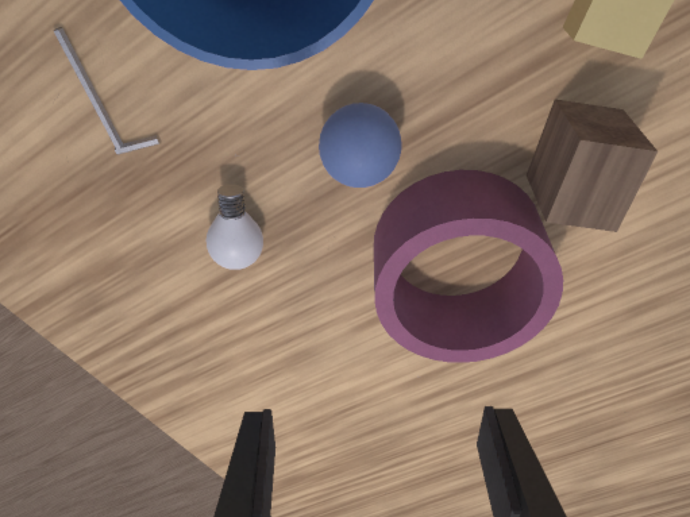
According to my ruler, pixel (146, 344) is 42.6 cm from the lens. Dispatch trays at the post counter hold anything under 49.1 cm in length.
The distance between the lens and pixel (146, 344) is 42.6 cm.
